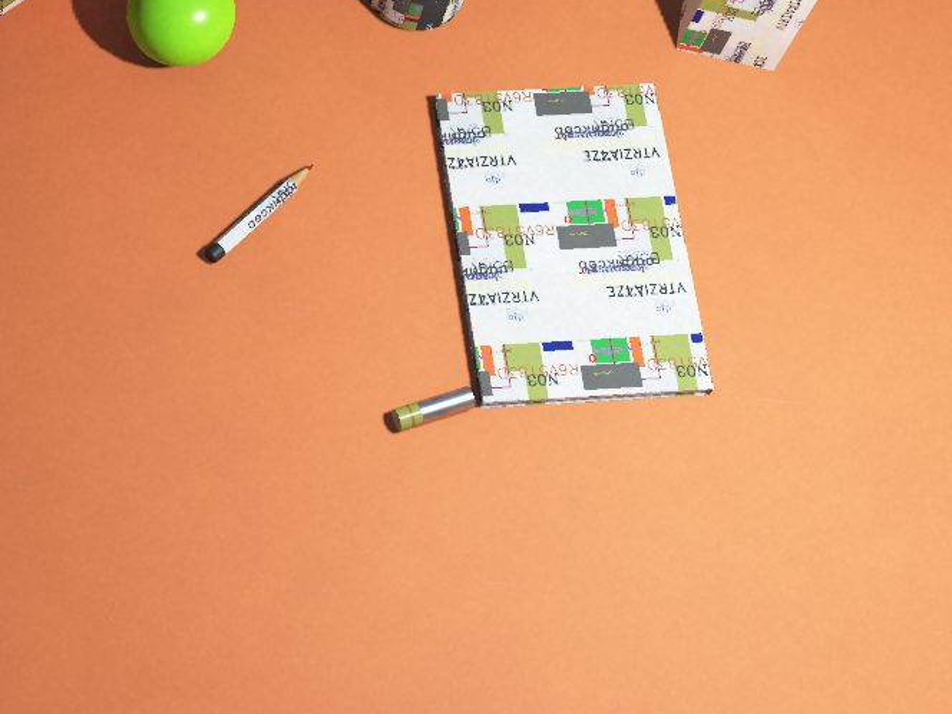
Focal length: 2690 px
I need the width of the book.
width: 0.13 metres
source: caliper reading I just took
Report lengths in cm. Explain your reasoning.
True size = 13.0 cm, as given
Answer: 13.0 cm
